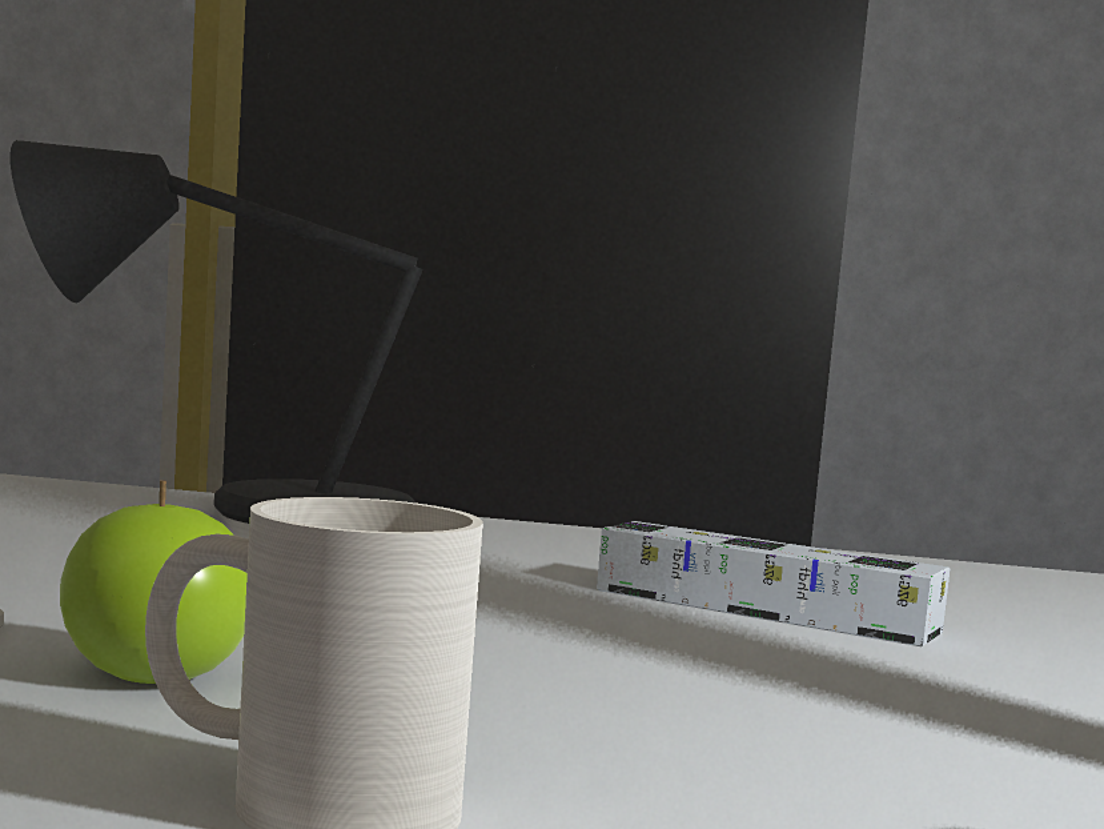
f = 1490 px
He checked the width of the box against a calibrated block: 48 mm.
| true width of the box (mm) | 48 |
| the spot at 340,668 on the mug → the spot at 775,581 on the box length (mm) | 499 |
